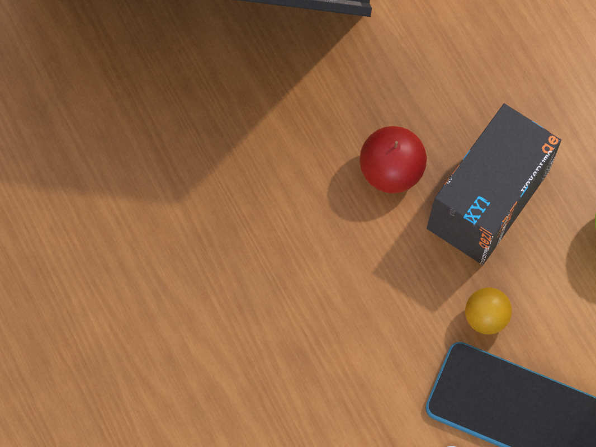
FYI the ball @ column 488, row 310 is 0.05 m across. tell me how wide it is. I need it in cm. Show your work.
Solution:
Actual size = 5.0 cm (your figure)
Answer: 5.0 cm
